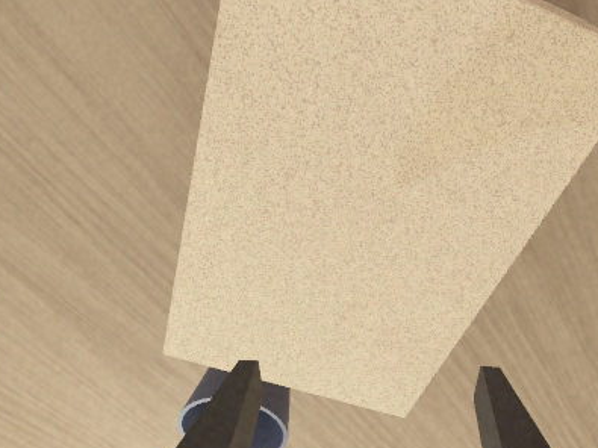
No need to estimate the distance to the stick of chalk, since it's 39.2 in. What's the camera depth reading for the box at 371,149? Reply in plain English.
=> About 7.8 in from the camera.
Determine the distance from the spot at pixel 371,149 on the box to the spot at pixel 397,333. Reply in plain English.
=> Approximately 4.2 in.
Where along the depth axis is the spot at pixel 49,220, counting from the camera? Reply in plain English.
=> Close to 14.3 in.
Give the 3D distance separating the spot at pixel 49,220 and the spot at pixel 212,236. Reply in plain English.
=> approx 7.2 in
